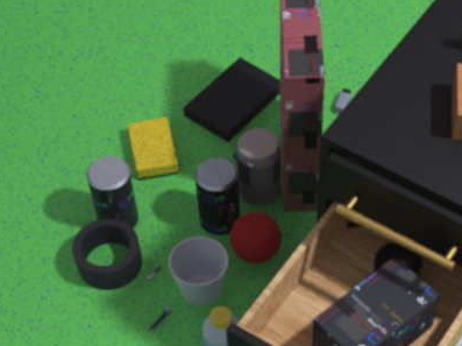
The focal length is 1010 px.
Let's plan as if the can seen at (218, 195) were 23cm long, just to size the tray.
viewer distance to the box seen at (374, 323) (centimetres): 113
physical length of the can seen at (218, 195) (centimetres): 13
